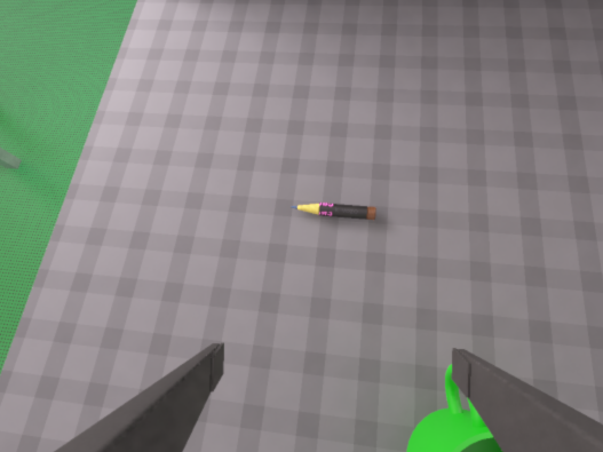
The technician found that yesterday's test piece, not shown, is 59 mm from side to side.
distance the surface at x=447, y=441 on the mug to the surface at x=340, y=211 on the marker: 207 mm
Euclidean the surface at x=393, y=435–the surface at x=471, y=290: 144 mm
